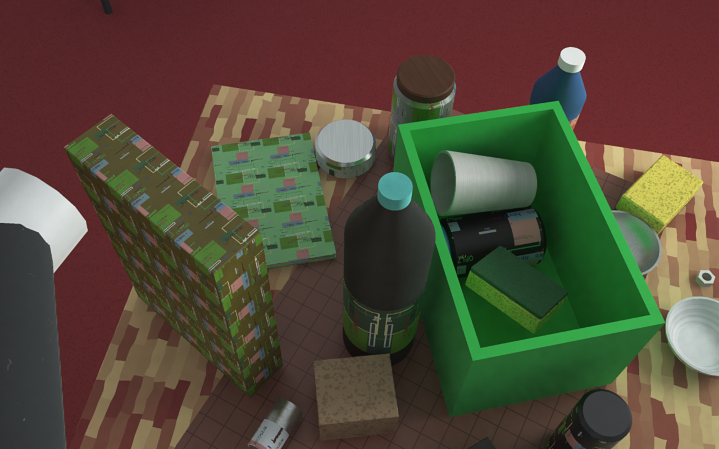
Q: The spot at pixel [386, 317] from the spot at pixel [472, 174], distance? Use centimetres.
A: roughly 20.9cm
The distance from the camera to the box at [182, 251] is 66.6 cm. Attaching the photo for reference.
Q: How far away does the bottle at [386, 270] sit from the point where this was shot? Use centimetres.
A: roughly 72.9cm
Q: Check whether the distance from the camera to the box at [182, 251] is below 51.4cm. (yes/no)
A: no
